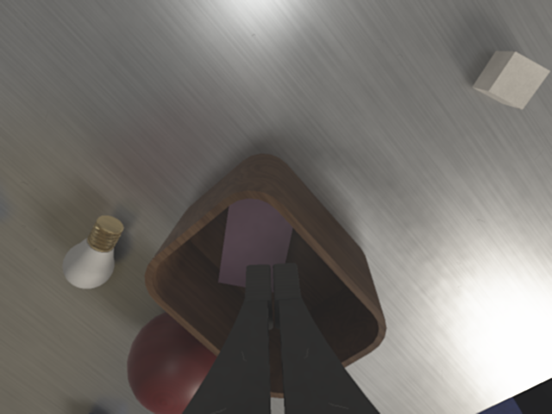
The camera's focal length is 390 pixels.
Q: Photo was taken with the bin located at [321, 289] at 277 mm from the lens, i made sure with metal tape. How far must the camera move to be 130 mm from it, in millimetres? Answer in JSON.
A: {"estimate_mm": 147}
